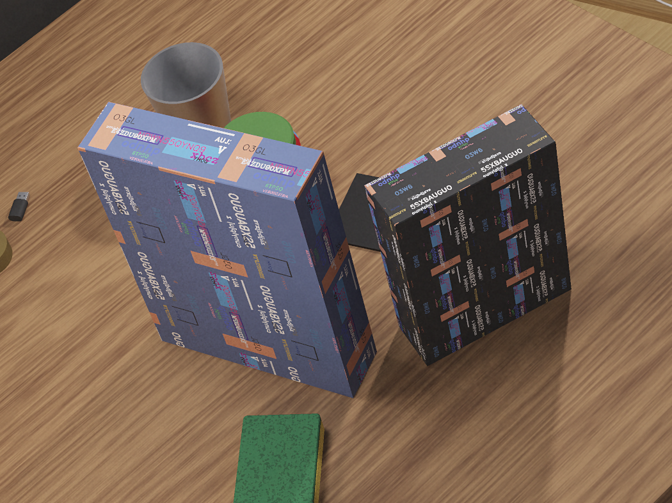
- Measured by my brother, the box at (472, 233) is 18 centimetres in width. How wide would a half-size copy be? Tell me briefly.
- That would be 9 centimetres.
